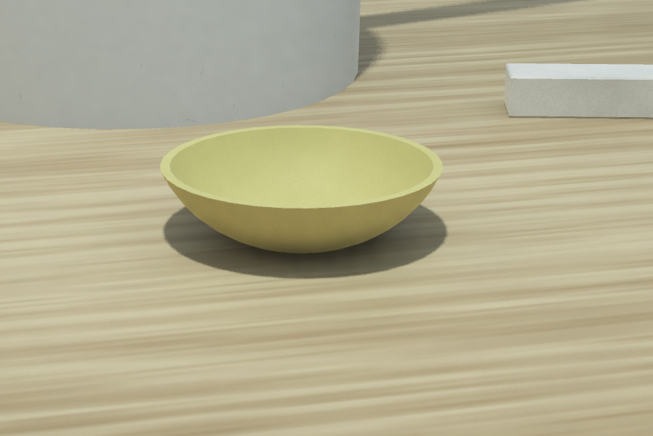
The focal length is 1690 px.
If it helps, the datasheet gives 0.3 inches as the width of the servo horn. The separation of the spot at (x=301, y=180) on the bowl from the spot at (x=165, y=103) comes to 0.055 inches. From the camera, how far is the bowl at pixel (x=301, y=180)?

Looks like 22.2 inches.

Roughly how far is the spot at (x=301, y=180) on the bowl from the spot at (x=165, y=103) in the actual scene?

Roughly 4.1 inches. The 0.055 inches figure must have the wrong number or unit.

